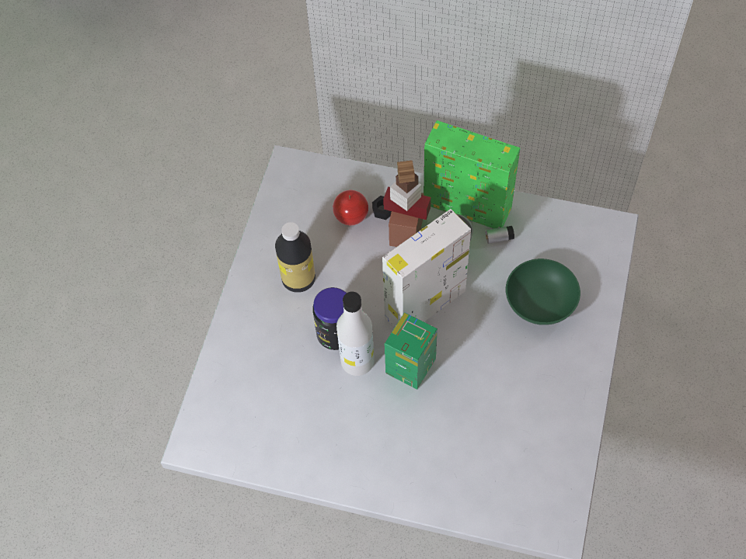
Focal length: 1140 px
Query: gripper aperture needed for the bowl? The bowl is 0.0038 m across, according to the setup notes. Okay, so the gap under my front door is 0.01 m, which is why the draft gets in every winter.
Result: About 0.13 m, going by the photo. Is 0.0038 m a typo?
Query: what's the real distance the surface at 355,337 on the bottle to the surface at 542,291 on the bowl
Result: 0.4 m.
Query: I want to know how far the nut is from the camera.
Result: 2.16 m.
